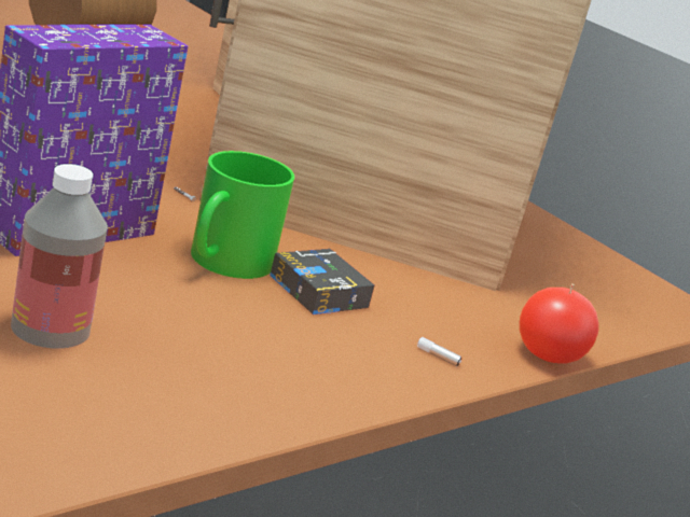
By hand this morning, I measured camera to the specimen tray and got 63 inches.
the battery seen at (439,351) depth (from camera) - 44.9 inches
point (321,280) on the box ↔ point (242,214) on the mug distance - 4 inches
